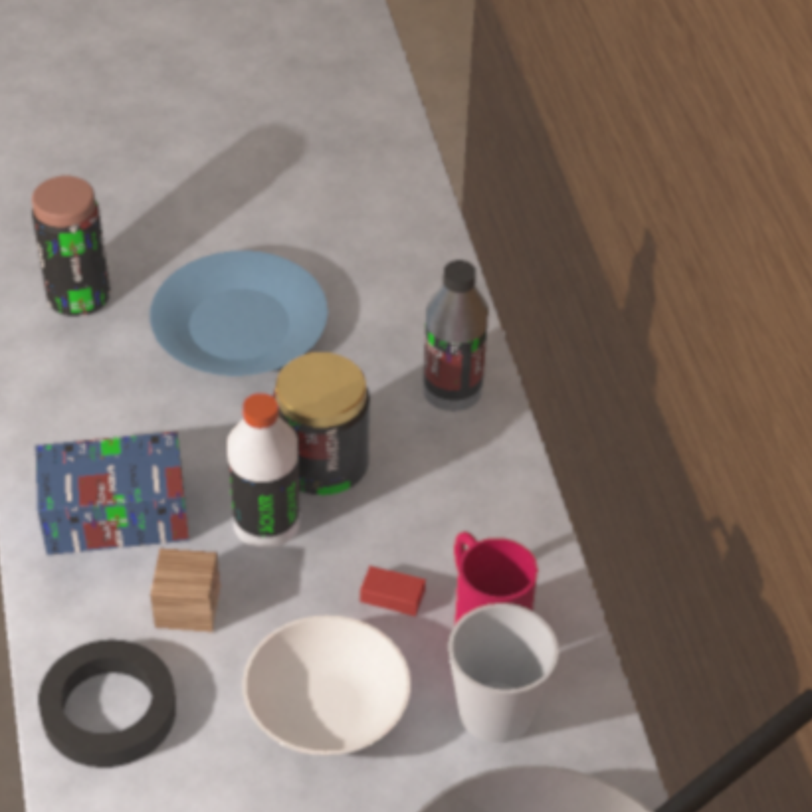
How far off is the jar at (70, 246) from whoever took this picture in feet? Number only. 5.8
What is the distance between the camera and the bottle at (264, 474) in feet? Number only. 5.2
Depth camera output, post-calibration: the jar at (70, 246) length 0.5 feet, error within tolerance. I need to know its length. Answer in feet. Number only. 0.5
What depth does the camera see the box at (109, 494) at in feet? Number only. 5.8
